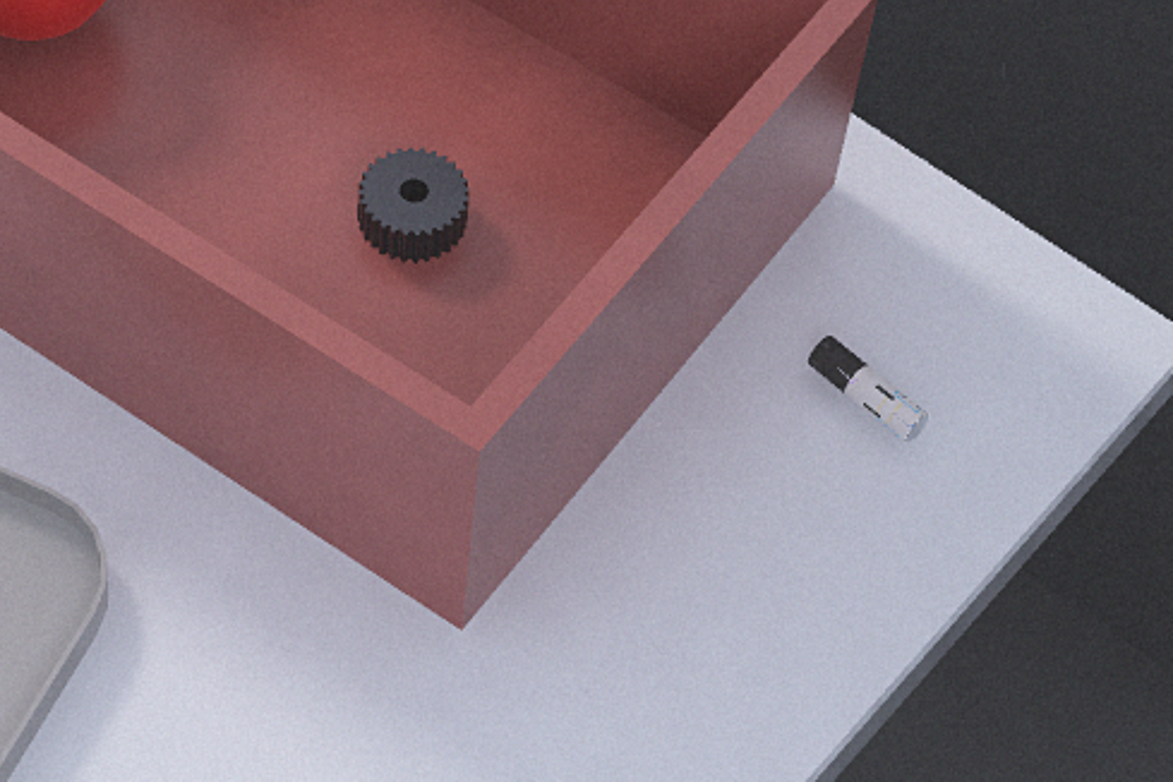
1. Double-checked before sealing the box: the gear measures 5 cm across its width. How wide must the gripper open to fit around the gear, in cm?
5
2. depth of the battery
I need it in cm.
143
